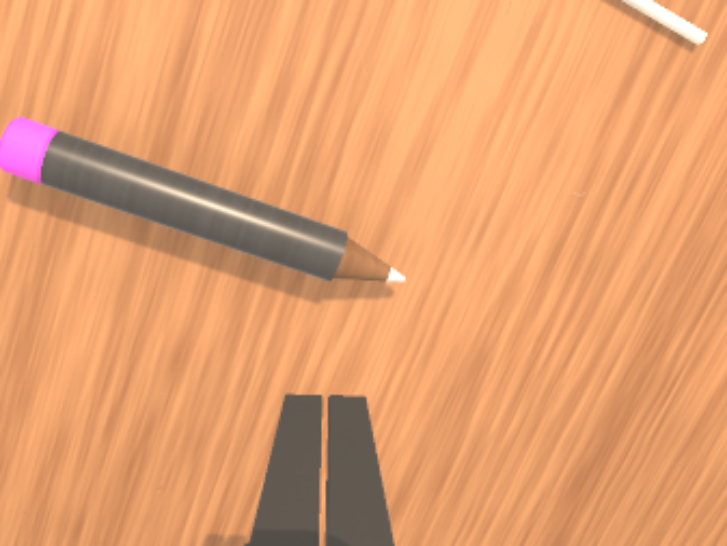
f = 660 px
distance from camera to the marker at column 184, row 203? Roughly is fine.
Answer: Approx. 18 centimetres.
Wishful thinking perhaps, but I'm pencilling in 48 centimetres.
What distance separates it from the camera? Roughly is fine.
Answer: Approx. 18 centimetres.
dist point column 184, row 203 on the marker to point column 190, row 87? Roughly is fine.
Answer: Approx. 3 centimetres.
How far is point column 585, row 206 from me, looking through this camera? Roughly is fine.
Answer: Approx. 21 centimetres.
